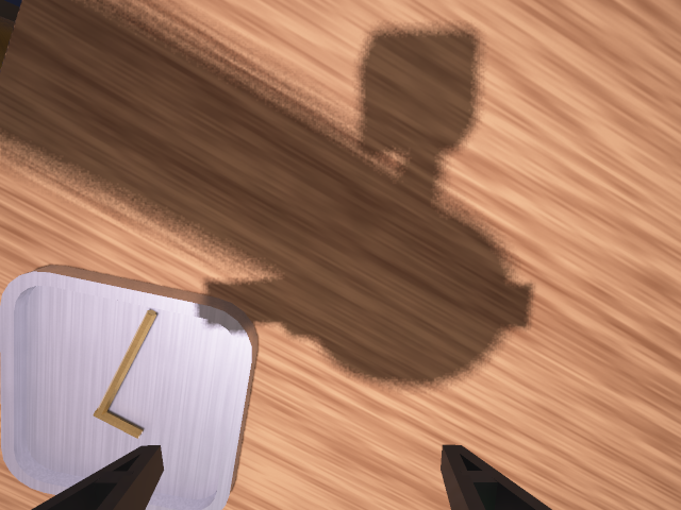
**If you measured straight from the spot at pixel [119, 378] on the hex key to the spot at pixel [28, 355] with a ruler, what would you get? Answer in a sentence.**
The distance is about 1.9 in.

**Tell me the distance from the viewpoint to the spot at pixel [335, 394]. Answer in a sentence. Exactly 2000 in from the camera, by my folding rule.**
Roughly 7.9 in. The 2000 in figure must have the wrong number or unit.

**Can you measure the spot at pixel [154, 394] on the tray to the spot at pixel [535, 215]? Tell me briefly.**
About 8 in apart.

